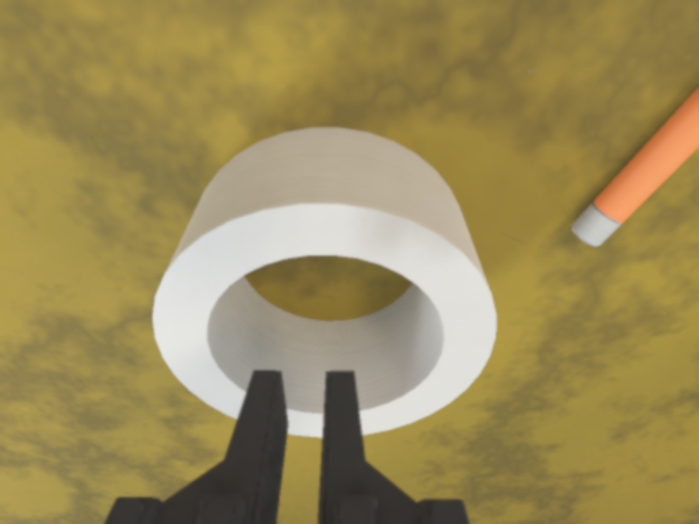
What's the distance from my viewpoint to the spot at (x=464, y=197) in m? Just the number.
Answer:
0.168
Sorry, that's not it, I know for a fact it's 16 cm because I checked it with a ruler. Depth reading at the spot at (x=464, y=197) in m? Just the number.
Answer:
0.16
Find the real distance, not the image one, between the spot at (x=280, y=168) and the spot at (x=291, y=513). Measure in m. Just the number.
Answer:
0.282
